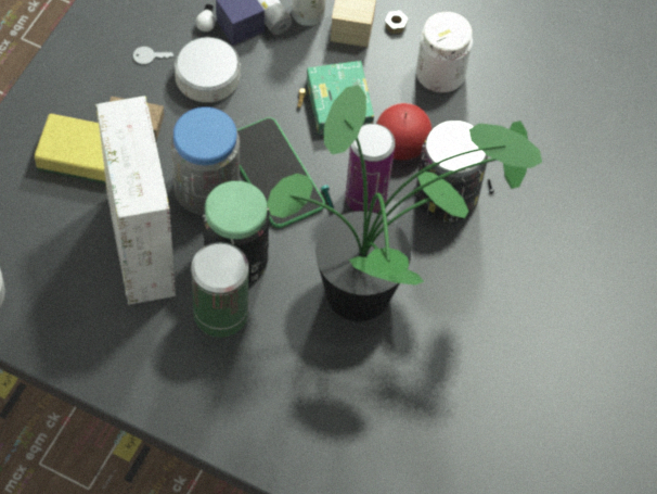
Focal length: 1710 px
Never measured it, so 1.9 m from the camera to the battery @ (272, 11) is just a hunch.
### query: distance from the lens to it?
Roughly 2.26 m.

